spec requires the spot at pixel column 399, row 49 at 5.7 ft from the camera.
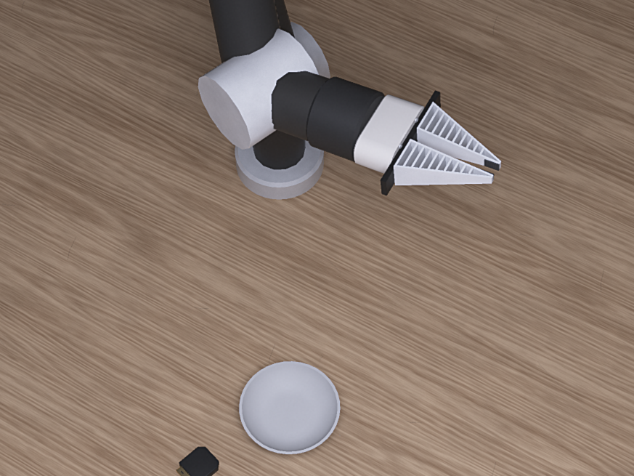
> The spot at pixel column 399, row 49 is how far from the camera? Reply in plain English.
The distance from the camera to the spot at pixel column 399, row 49 is 5.8 ft.
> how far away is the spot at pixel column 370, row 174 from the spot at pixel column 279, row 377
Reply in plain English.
The vector from the spot at pixel column 279, row 377 to the spot at pixel column 370, row 174 has a length of 1 ft.
